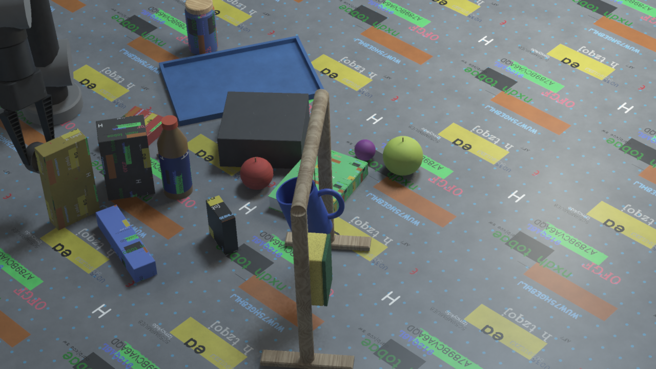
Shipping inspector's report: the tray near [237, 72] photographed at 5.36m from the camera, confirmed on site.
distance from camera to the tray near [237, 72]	5.36m
